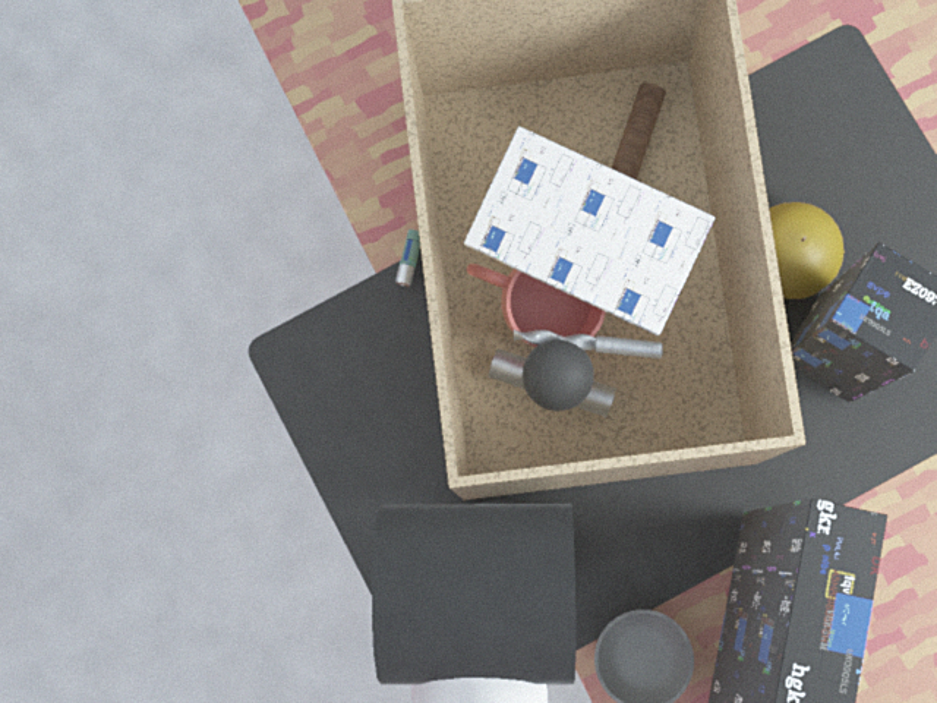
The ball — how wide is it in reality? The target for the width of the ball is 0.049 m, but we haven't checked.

0.055 m, roughly.

